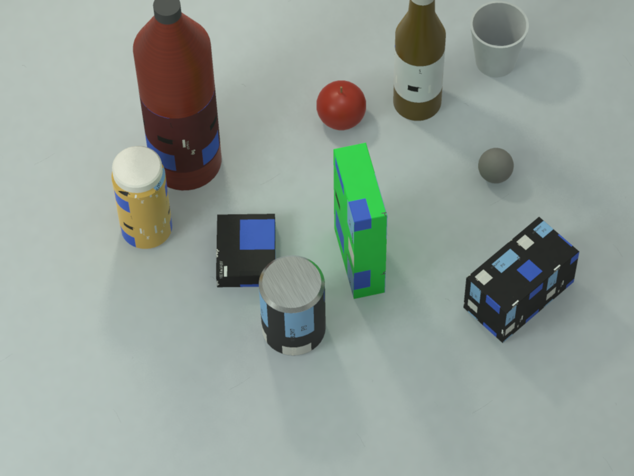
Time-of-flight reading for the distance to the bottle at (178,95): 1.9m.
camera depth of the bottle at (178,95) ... 1.9m
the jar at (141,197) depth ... 1.92m
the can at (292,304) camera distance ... 1.87m
